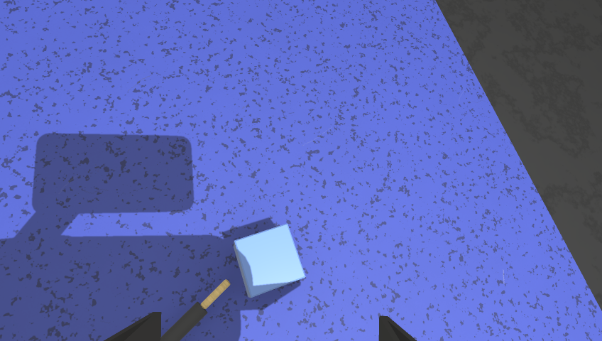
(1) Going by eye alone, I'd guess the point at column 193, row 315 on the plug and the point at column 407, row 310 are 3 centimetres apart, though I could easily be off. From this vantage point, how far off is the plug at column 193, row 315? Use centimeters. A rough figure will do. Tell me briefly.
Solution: Somewhere near 17 centimetres.
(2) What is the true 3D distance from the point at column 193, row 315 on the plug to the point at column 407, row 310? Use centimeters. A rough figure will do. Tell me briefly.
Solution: roughly 12 centimetres
